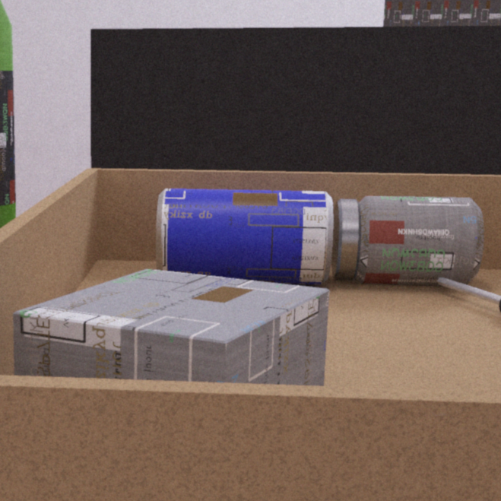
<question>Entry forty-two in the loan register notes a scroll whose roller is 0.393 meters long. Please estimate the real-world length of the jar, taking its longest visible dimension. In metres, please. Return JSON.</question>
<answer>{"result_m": 0.101}</answer>
